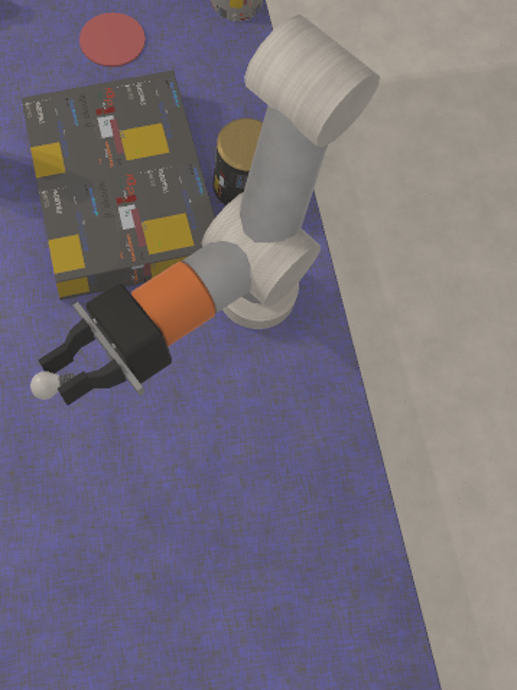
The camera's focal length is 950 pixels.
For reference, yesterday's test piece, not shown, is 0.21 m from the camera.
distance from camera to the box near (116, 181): 1.14 m
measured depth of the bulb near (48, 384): 0.81 m
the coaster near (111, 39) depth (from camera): 1.28 m
